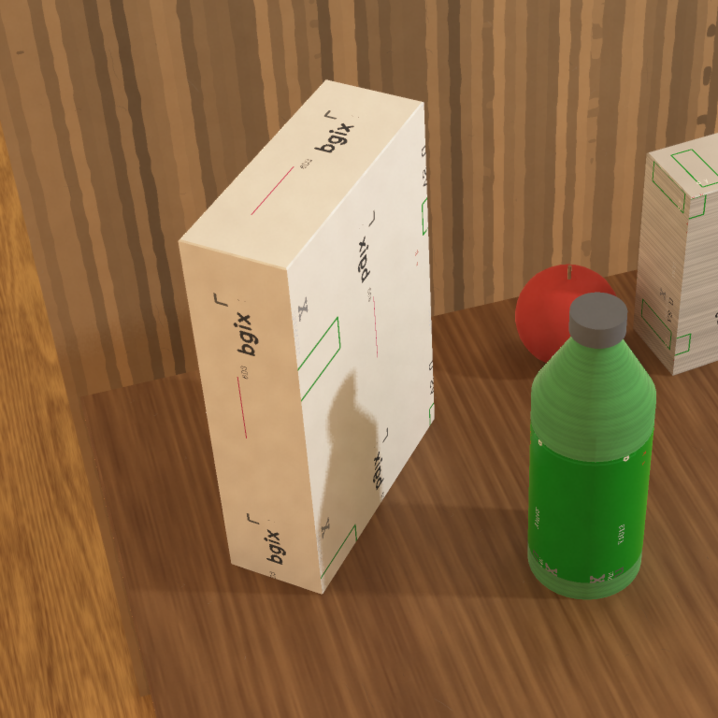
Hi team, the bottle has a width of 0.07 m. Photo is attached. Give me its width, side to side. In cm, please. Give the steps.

Actual size = 7.0 cm (your figure)
So the width is 7.0 cm.
